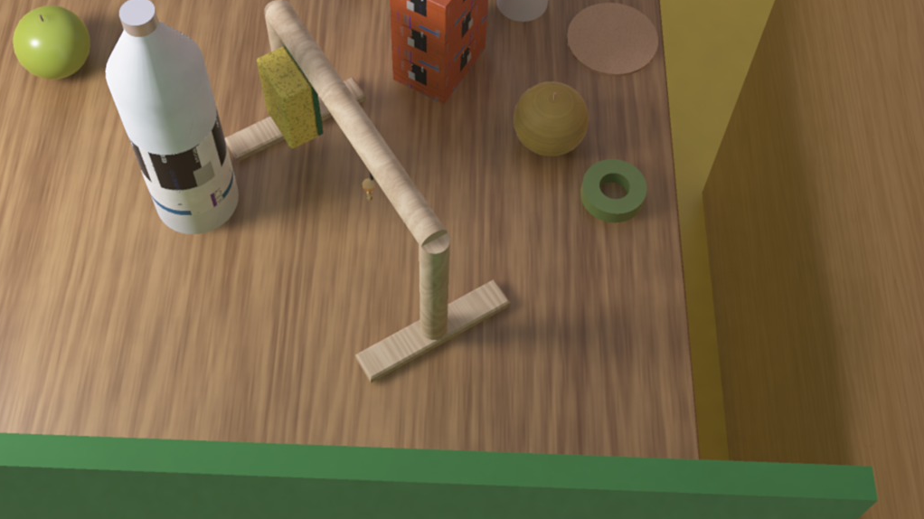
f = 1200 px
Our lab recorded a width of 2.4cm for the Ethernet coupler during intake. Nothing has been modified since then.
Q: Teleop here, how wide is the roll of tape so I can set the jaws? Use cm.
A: 6.8cm, roughly.
